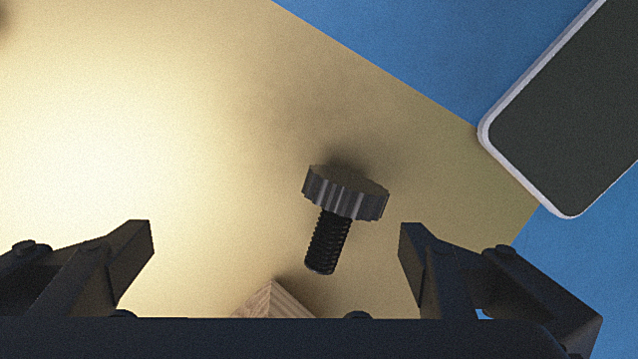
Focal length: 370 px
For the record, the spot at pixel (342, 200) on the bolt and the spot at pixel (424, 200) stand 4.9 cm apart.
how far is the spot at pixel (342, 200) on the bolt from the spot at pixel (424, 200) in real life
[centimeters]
Straight line: 4.9 cm.
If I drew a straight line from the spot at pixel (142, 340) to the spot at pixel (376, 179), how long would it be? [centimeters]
It comes to 12.1 cm.
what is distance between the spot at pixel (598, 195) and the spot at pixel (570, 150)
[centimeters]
2.4 cm
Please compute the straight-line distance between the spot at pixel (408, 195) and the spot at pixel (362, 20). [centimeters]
It comes to 6.9 cm.
